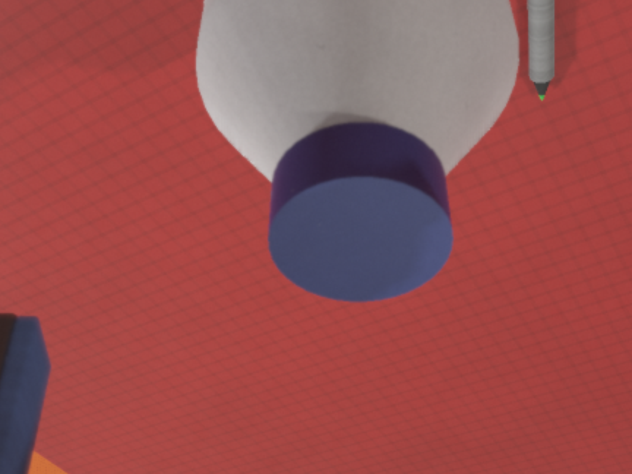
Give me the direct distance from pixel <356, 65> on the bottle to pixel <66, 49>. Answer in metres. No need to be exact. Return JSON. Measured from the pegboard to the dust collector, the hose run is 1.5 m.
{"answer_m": 0.18}
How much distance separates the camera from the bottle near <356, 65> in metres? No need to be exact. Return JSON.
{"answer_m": 0.15}
